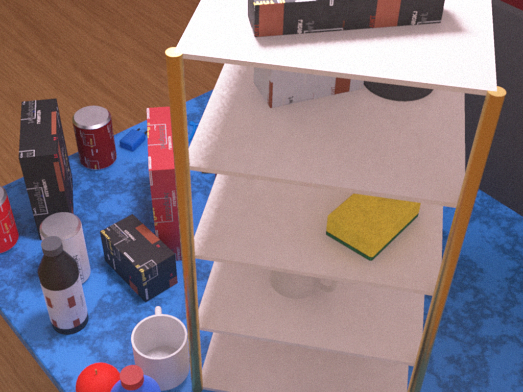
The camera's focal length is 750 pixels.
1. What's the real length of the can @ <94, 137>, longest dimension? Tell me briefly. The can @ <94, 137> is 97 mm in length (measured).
According to the information above, 97 mm.
